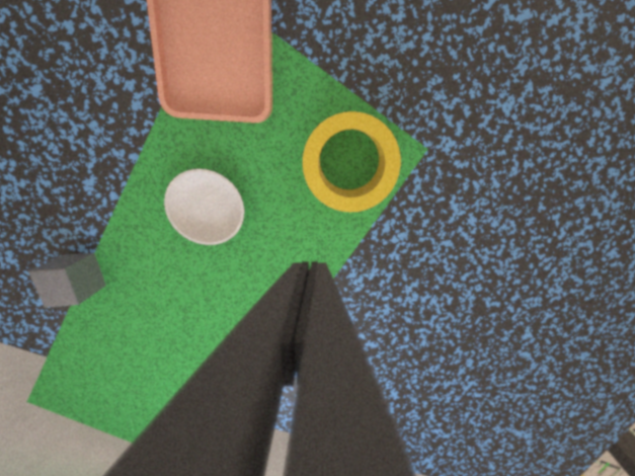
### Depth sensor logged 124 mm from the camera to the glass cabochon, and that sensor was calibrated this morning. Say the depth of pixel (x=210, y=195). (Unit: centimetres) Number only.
41.4

